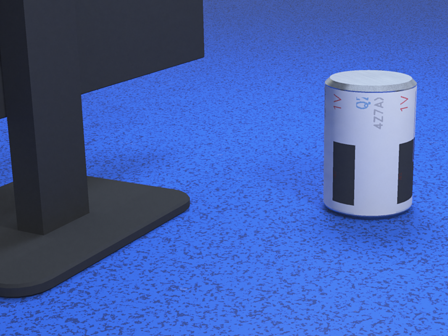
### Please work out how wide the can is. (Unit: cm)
7.2

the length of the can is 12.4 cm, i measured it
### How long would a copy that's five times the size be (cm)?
62

